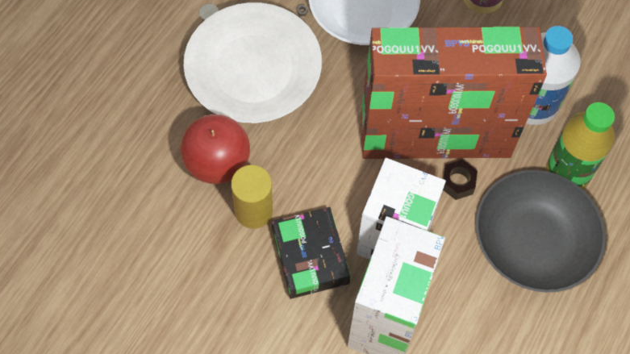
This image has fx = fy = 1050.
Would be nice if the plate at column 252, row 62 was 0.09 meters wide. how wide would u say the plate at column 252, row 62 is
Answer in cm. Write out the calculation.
Depth ≈ 130.9 cm
Edges: (184, 62), (321, 62)
Size in pixels = 321 - 184 = 137 px
Physical size = depth * size in pixels / focal length = 130.9 * 137 / 1050 = 17.1 cm
